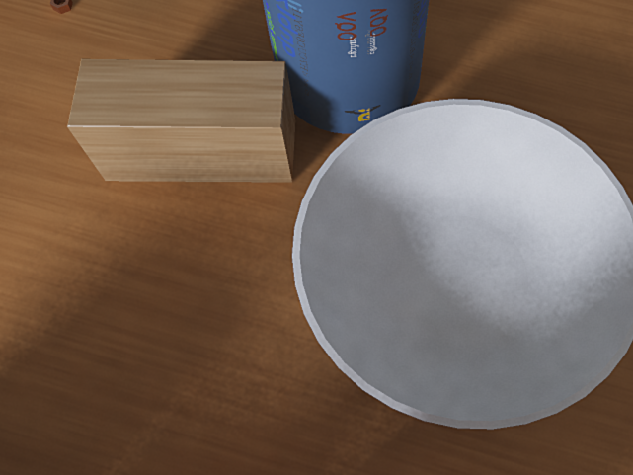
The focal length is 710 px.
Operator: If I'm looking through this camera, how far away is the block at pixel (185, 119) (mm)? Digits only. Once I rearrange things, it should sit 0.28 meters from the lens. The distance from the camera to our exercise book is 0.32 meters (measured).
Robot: 316
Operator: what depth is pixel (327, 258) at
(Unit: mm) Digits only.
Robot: 314
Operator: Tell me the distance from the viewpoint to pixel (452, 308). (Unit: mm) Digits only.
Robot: 320
